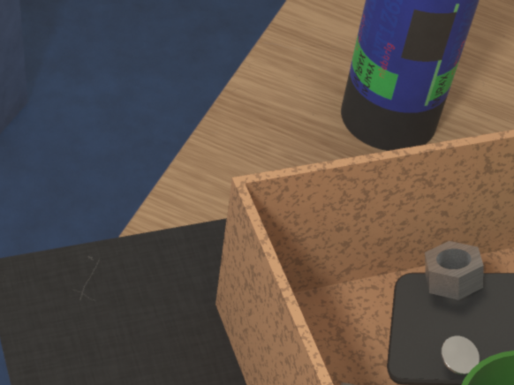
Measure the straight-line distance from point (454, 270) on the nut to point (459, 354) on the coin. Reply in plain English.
The Euclidean distance from point (454, 270) on the nut to point (459, 354) on the coin measures 50 millimetres.
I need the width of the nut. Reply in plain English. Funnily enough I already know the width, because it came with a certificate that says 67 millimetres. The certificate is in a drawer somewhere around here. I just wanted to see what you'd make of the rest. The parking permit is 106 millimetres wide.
The true width of the nut is 67 millimetres.
